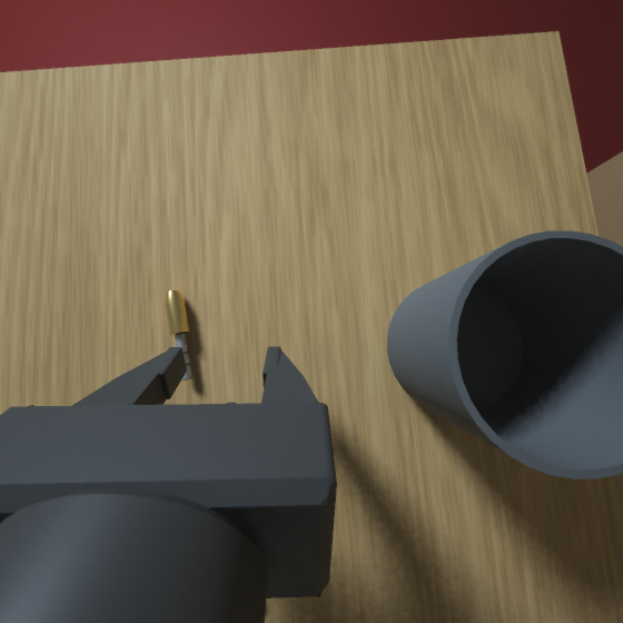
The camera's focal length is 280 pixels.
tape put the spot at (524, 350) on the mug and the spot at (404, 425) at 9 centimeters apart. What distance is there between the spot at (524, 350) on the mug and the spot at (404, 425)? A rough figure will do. 9 centimeters
